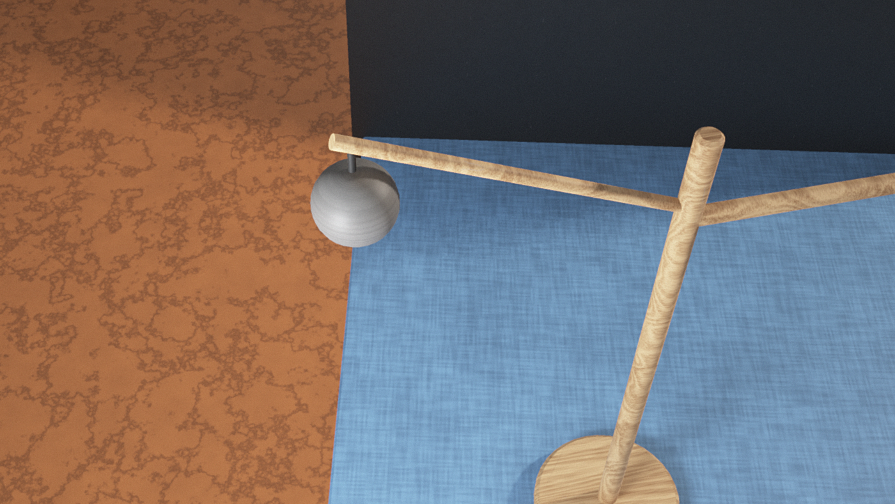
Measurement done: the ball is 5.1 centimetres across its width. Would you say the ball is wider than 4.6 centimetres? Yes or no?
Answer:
Yes.
